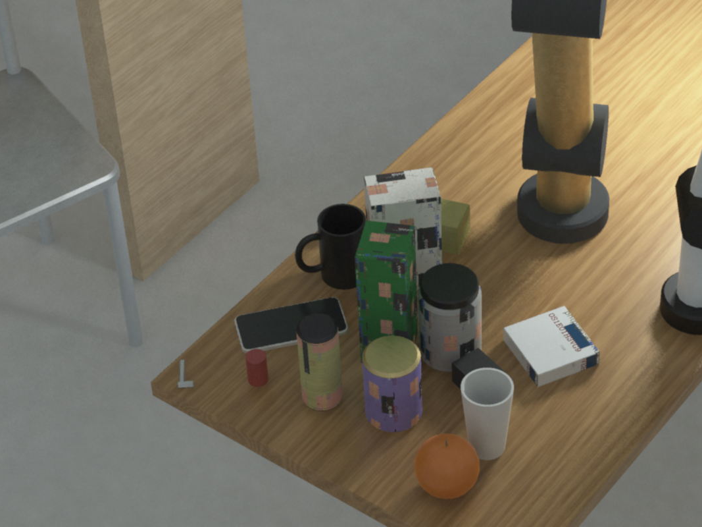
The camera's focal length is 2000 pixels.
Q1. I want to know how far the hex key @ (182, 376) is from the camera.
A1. The range from the camera to the hex key @ (182, 376) is 2.66 m.

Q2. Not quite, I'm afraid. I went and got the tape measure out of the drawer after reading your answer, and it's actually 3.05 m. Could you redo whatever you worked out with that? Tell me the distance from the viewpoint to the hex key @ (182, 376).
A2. The camera is separated from the hex key @ (182, 376) by 3.05 m.

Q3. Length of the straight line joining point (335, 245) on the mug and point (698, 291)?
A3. The vector from point (335, 245) on the mug to point (698, 291) has a length of 0.56 m.

